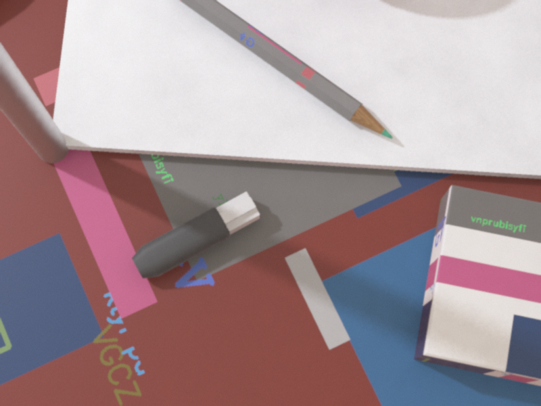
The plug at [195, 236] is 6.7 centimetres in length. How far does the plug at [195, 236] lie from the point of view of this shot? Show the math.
Physical size = 6.7 cm (your figure)
Edges: (137, 268), (254, 203)
Size in the image = √((254 - 137)² + (268 - 203)²) = 134 px
Focal length ≈ 920 px
Depth = focal length × physical size / size in the image = 920 × 6.7 / 134 = 46.0 cm
